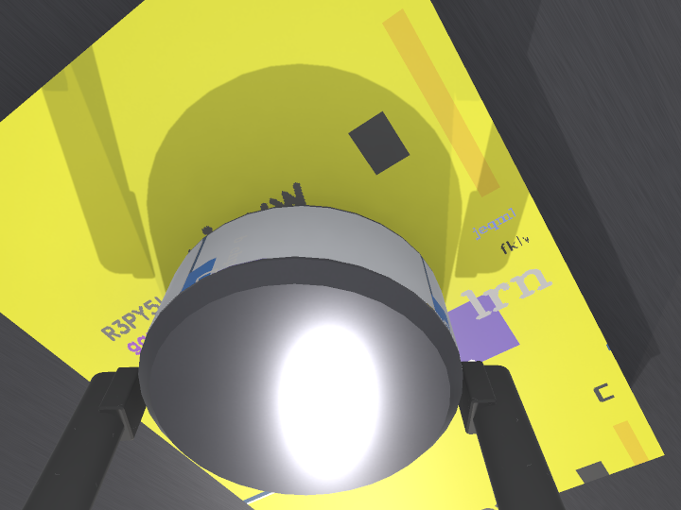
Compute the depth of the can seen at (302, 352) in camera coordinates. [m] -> 0.124 m.
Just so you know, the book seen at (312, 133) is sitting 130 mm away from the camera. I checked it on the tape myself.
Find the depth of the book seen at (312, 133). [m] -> 0.13 m.
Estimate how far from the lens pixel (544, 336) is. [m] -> 0.166 m.
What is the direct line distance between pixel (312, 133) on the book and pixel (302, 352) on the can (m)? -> 0.054 m.
